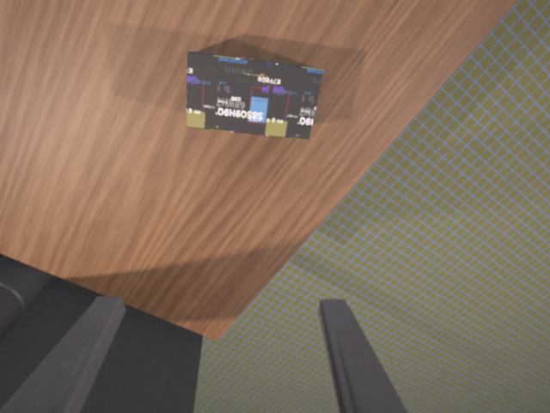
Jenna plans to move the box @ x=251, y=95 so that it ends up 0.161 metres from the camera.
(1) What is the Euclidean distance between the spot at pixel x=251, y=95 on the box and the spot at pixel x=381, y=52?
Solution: About 0.178 metres apart.
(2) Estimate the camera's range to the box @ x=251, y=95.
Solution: Somewhere near 0.315 metres.
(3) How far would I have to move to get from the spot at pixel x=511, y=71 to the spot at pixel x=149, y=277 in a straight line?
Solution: Estimated: 1.229 metres.
